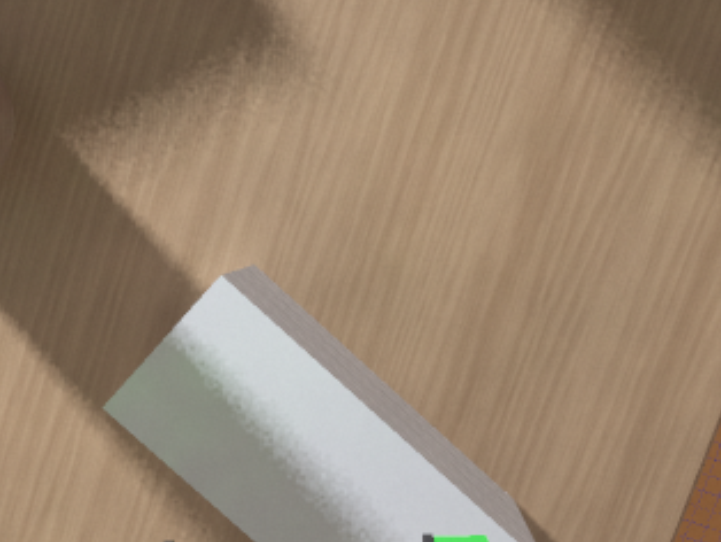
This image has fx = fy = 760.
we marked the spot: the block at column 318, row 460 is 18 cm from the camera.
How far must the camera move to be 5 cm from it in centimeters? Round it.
13
